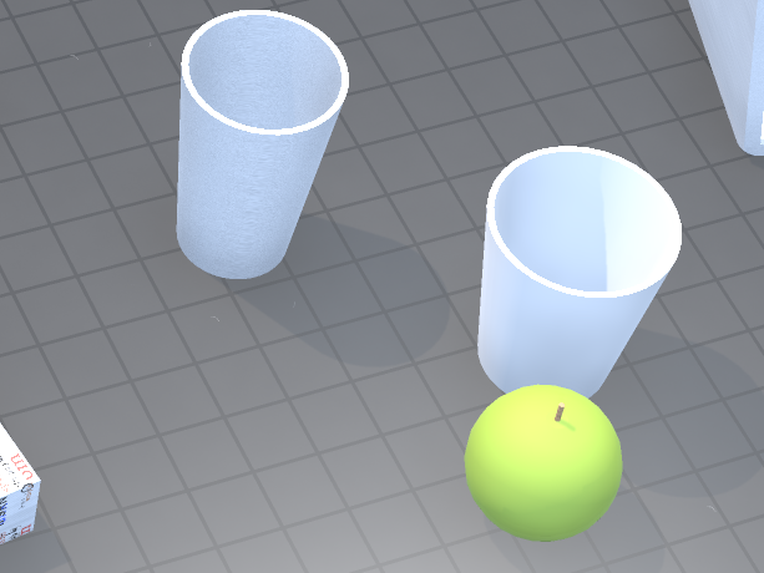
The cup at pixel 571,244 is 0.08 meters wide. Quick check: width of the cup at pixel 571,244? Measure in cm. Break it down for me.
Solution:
Physical size ≈ 8.0 cm (as stated)
There's nothing to calculate: the width is 8.0 cm.
